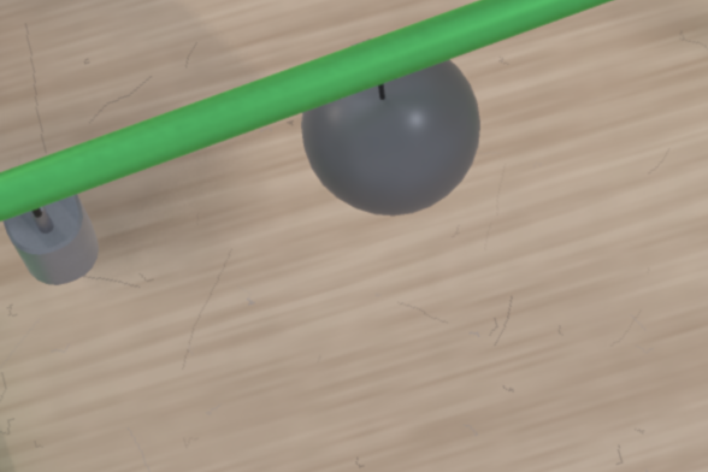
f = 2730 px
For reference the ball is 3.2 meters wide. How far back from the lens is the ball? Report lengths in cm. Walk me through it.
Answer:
3.2 meters can't be right, so I'll go by the picture.
True size: about 5.4 cm
Edge pixels: (318, 177), (480, 118)
Apparent size = sqrt((480 - 318)^2 + (177 - 118)^2) = 172 px
Depth = focal length * true size / apparent size = 2730 * 5.4 / 172 = 85.7 cm
